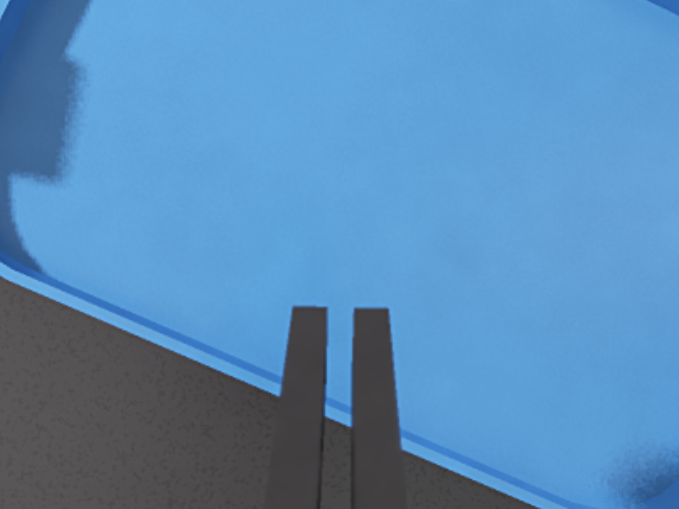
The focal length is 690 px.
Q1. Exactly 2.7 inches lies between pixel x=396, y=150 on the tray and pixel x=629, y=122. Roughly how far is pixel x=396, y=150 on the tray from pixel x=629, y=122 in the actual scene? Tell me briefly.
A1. I get 2.7 inches.

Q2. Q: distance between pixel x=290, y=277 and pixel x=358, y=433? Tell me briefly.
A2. Straight line: 4 inches.

